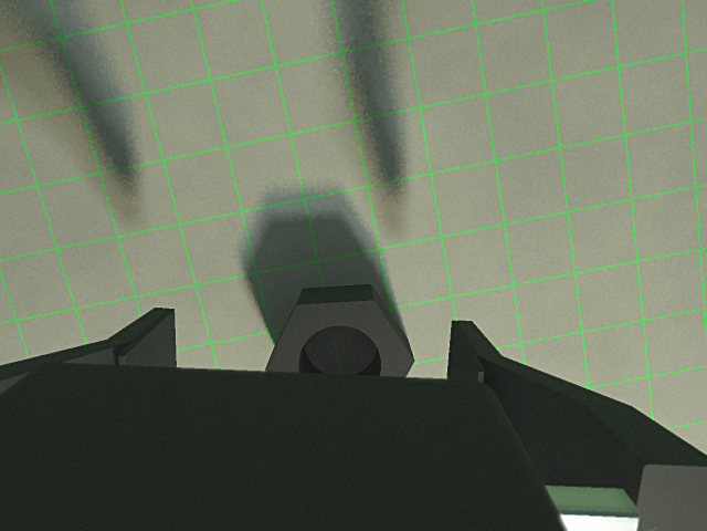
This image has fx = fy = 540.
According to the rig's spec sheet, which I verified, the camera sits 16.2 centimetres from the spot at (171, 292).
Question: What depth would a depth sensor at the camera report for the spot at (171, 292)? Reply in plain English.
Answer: The depth is 16.2 centimetres.

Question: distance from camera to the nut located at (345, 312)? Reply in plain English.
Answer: Depth: 14.4 centimetres.

